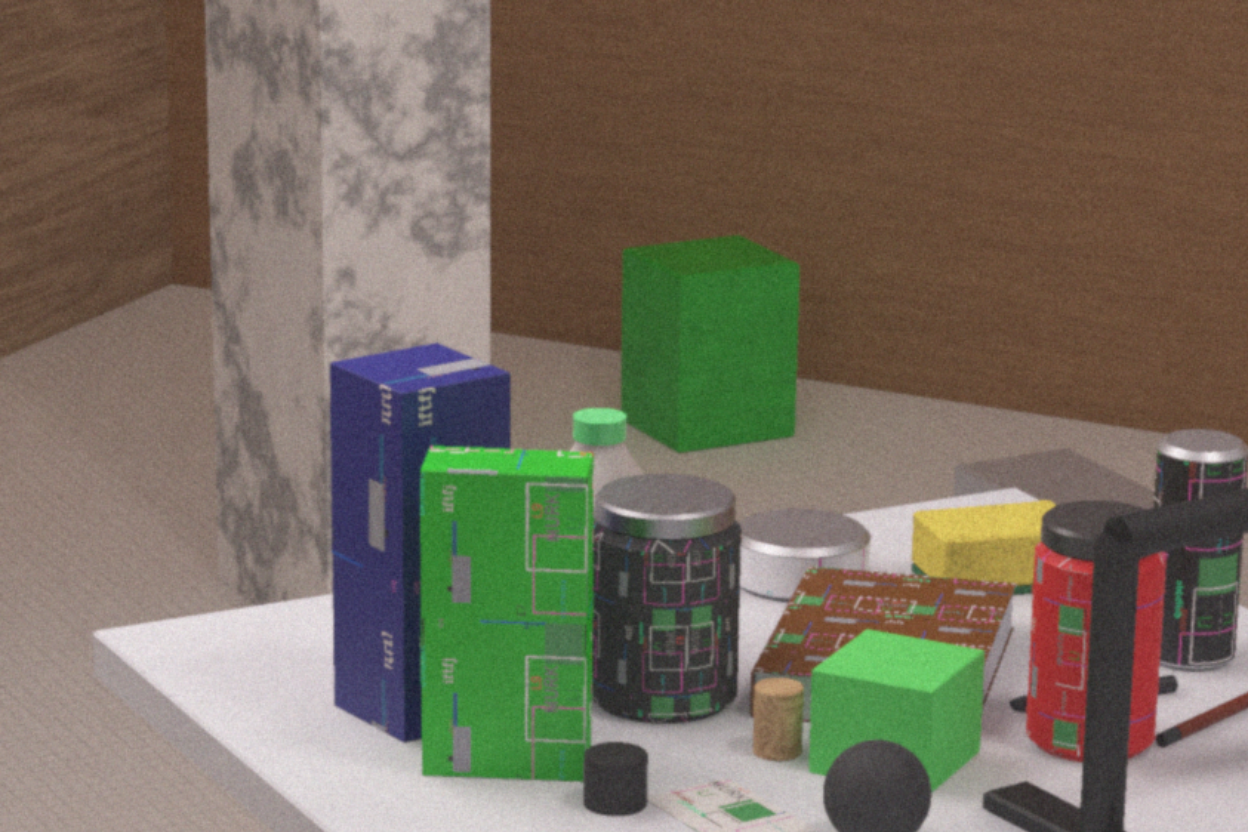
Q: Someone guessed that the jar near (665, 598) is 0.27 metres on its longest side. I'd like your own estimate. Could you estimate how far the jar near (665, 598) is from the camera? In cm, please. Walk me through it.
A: Physical size ~ 13.9 cm
Edges: (663, 723), (669, 474)
Size in the image = sqrt((669 - 663)**2 + (723 - 474)**2) = 249 px
Focal length ~ 4180 px
Depth = focal length * physical size / size in the image = 4180 * 13.9 / 249 = 233.3 cm
